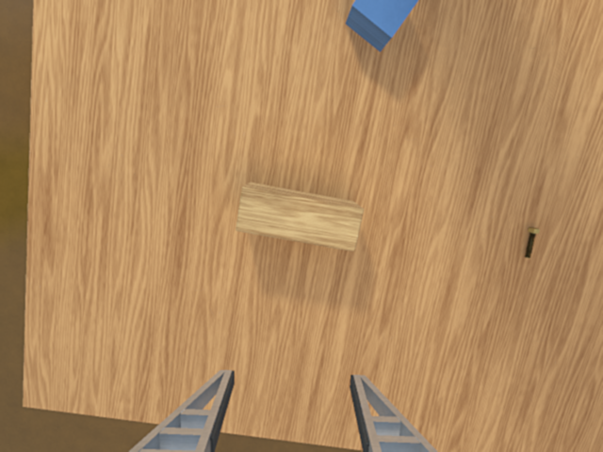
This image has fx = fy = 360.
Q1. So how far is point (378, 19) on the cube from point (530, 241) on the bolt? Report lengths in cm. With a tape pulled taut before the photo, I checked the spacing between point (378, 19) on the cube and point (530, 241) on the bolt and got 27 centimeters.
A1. 27

